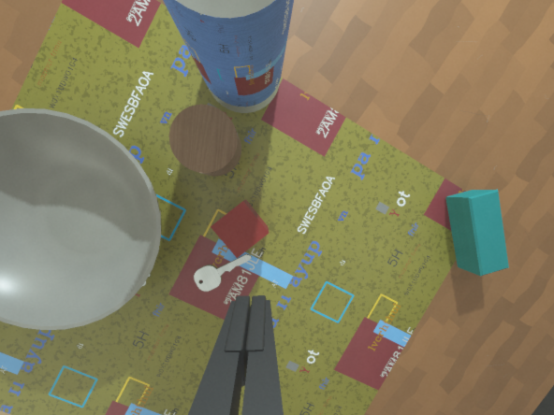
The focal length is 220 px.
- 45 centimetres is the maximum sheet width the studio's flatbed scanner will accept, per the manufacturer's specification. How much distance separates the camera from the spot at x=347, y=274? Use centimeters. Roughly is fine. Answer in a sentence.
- The camera is separated from the spot at x=347, y=274 by 22 centimetres.
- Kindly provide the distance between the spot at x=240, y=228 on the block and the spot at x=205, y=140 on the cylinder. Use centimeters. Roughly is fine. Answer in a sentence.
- In the real scene, the spot at x=240, y=228 on the block and the spot at x=205, y=140 on the cylinder are separated by 7 centimetres, point to point.
